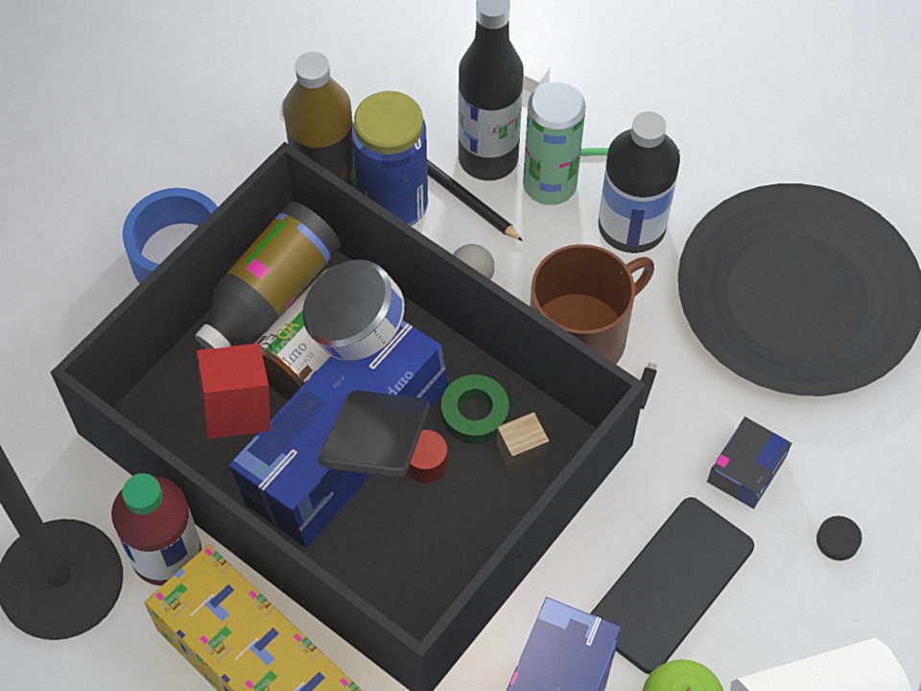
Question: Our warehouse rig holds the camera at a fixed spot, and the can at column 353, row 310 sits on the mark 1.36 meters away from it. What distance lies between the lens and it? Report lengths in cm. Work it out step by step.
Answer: Depth = 136.0 cm (given)
There's nothing to calculate: the depth is 136.0 cm.
